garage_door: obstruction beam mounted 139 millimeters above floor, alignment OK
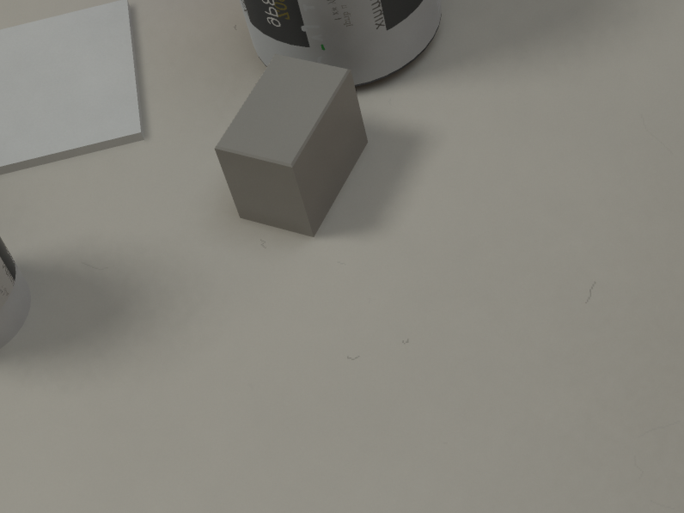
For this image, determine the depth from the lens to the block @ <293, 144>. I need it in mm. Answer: 454 millimeters
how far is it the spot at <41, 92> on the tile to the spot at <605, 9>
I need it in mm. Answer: 218 millimeters
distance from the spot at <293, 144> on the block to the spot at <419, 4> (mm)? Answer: 86 millimeters
